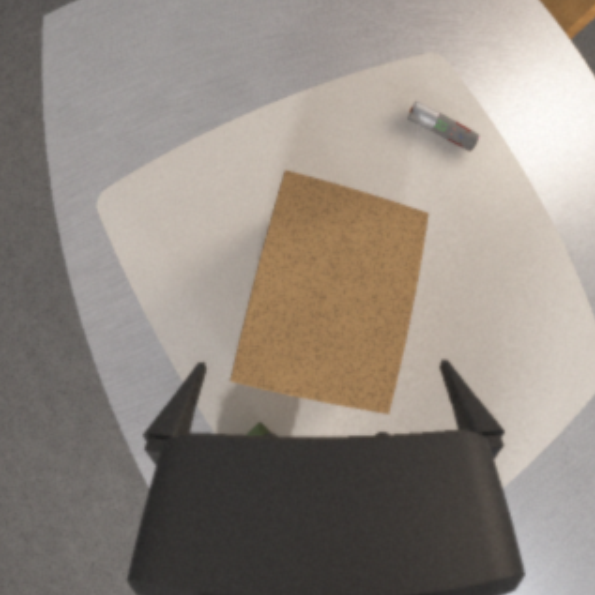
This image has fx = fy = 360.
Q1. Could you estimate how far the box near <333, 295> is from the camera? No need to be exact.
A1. Looks like 0.2 meters.

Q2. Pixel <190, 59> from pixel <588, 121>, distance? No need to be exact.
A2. Estimated: 0.51 meters.

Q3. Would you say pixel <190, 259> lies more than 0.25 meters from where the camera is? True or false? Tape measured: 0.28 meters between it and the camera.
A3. true

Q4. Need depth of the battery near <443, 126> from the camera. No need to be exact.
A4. It's 0.3 meters away.

